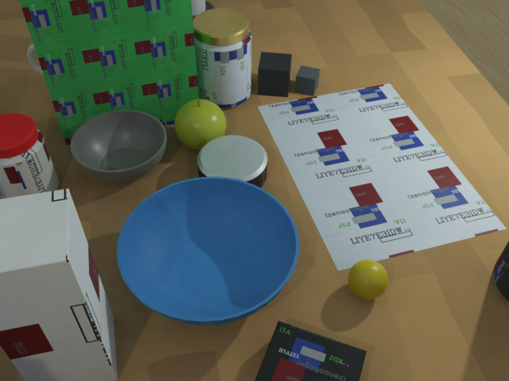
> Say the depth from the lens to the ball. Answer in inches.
The camera is 20.4in from the ball.
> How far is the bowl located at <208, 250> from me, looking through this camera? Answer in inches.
Estimated at 22.8in.
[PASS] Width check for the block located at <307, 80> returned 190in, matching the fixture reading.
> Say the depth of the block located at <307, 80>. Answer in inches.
Estimated at 30.2in.
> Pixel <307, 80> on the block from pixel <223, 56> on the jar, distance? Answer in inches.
approx 5.5in
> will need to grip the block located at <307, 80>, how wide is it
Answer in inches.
190in can't be right. It looks like about 1.3in.
